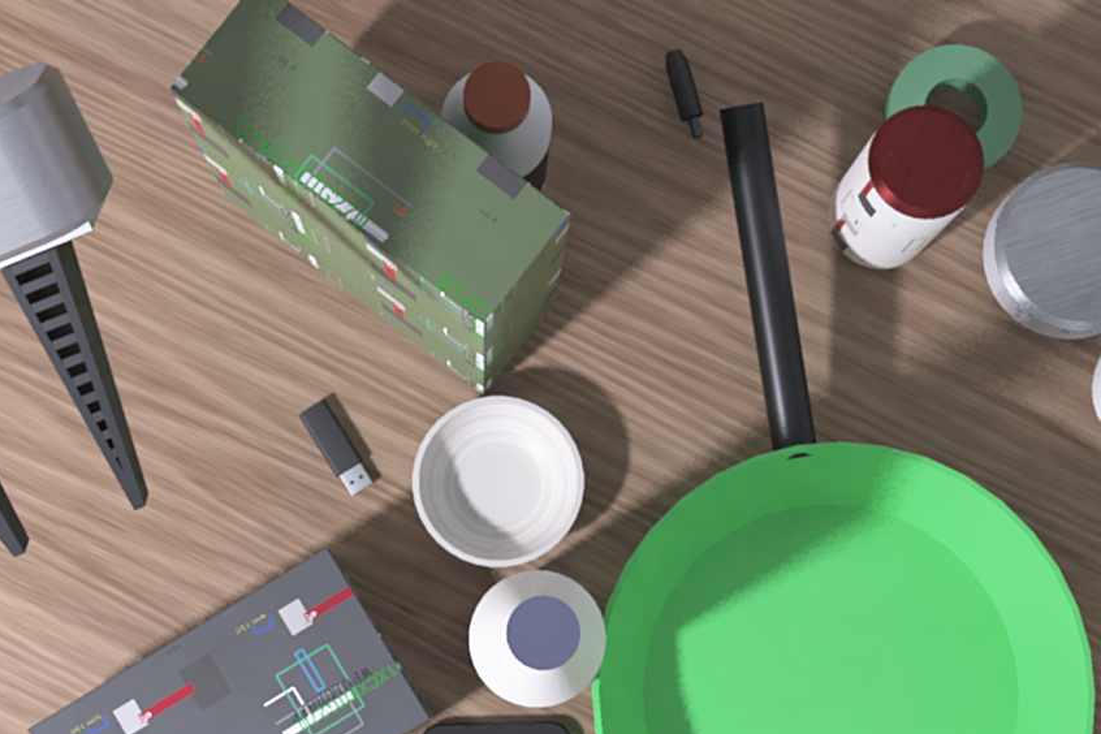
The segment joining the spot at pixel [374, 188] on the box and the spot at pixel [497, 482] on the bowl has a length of 25 cm.
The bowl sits 119 cm from the camera.
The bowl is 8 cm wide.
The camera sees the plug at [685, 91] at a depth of 115 cm.
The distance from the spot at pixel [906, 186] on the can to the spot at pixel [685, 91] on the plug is 16 cm.
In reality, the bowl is 8 cm wide.
